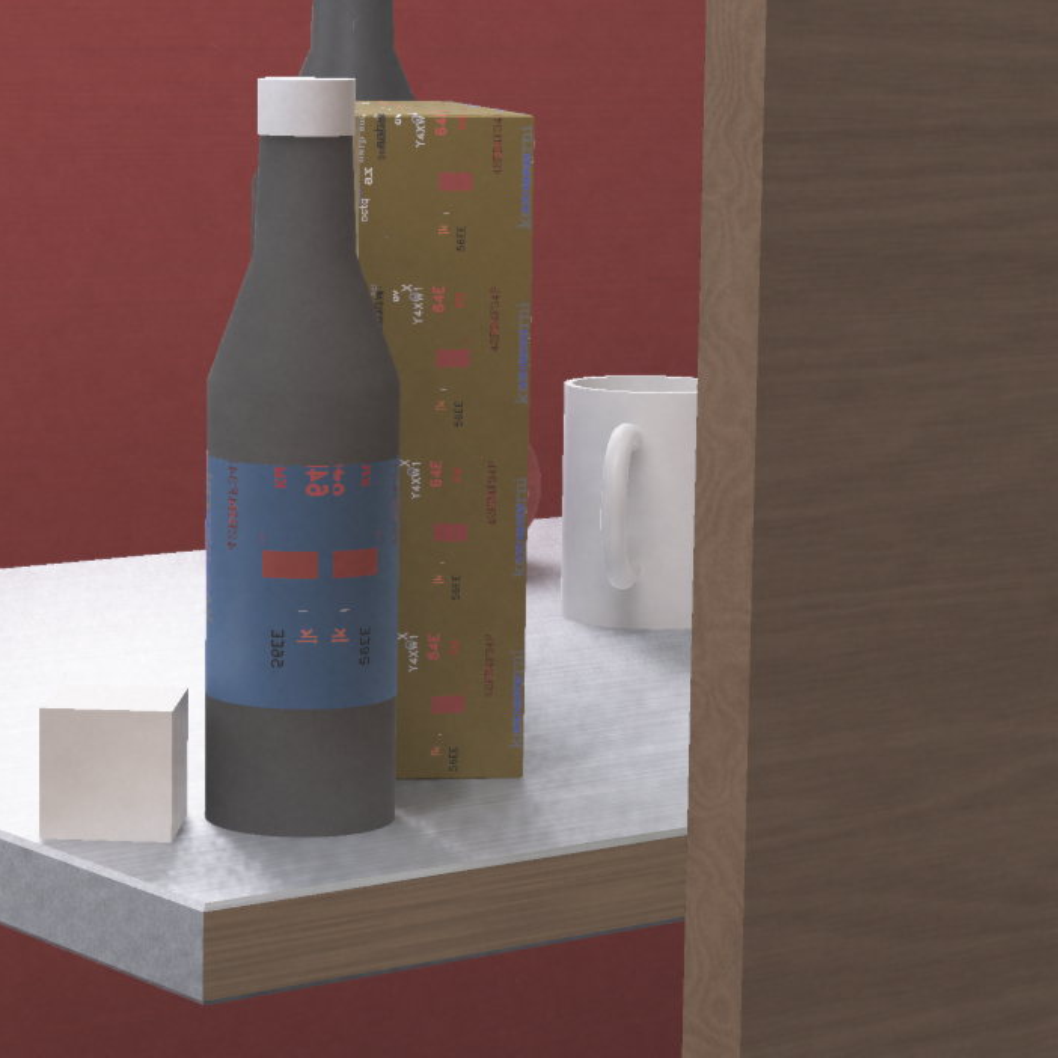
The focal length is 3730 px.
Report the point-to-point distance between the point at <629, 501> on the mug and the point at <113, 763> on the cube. Measured point to point, the point at <629, 501> on the mug and the point at <113, 763> on the cube are 44.4 cm apart.
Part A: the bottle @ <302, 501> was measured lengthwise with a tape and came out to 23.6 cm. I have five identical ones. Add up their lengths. It works out to 118 cm.
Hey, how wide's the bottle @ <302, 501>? The bottle @ <302, 501> has a width of 6 cm.
